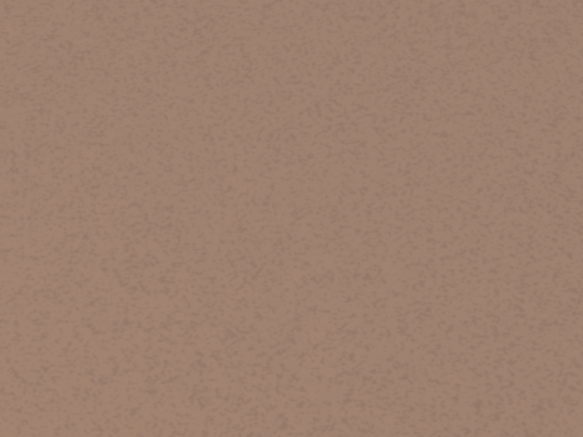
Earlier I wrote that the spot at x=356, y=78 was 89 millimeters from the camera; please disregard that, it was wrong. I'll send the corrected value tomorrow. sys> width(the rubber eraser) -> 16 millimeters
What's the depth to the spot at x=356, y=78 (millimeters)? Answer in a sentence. The depth of the spot at x=356, y=78 is 591 millimeters.
